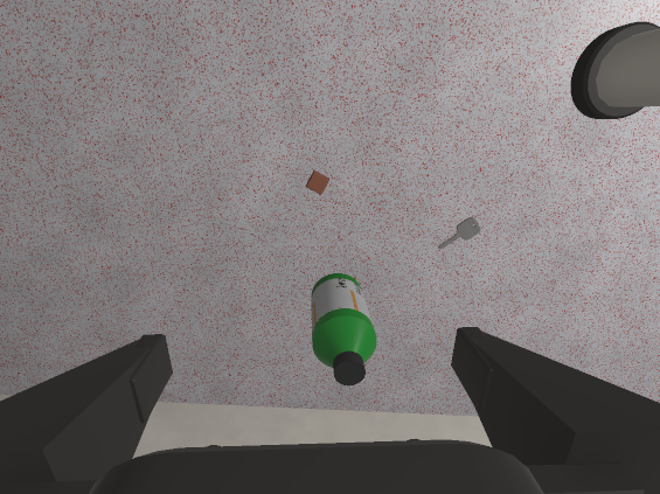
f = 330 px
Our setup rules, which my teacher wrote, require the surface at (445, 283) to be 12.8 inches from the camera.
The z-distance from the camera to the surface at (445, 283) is 17.5 inches.
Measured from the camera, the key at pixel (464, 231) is 16.3 inches away.
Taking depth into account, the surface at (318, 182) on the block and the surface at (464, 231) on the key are 7.6 inches apart.
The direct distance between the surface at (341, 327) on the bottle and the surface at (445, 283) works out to 7.3 inches.
